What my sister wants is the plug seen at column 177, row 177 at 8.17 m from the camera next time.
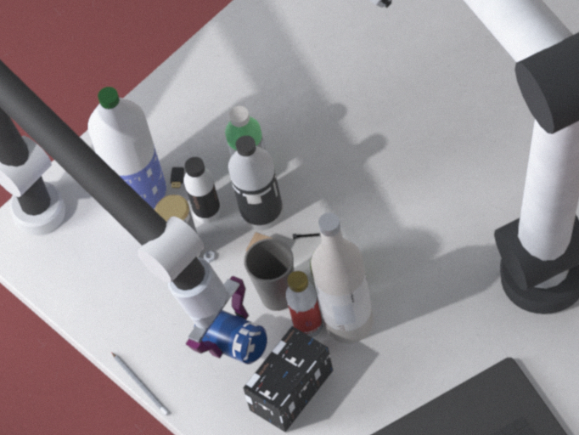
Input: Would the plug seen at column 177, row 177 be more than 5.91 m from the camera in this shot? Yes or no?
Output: No.
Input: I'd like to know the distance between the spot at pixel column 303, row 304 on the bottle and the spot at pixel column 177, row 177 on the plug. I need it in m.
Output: It's about 0.38 m.
